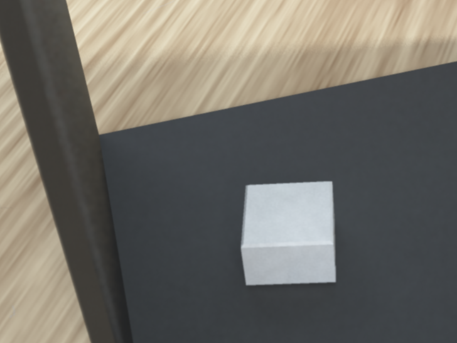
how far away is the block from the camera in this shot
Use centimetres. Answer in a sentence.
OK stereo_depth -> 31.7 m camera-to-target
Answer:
I think there's been a mix-up: it looks like 31.7 centimetres, not 31.7 m.
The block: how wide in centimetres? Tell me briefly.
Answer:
About 2.8 centimetres across.
